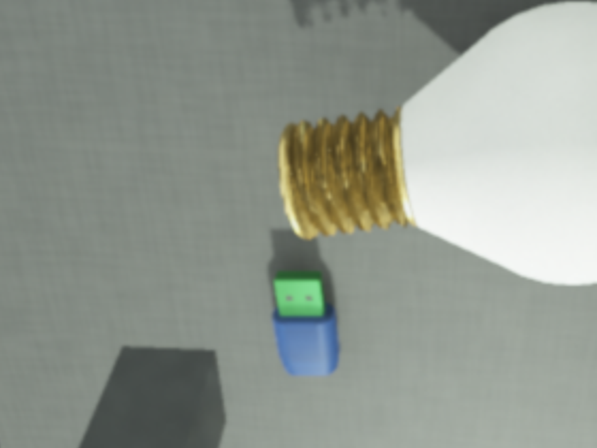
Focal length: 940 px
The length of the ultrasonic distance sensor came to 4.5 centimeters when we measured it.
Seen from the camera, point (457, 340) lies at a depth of 25.8 centimeters.
